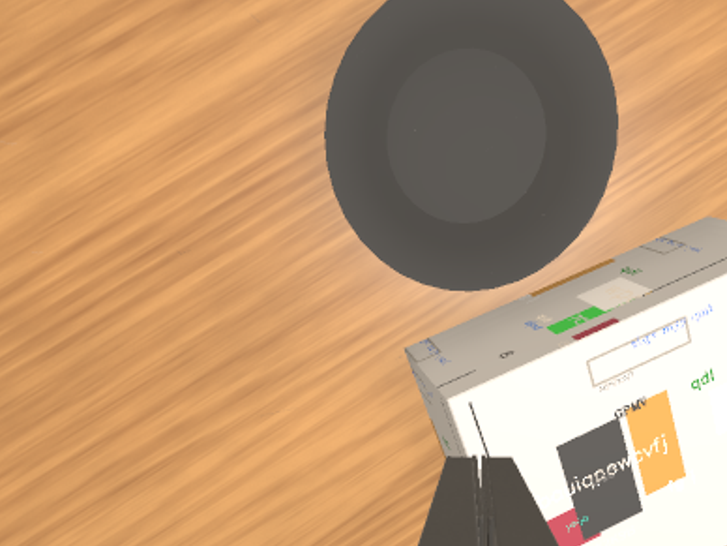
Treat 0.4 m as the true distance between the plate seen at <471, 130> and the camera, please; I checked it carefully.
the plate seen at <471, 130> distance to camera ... 0.4 m
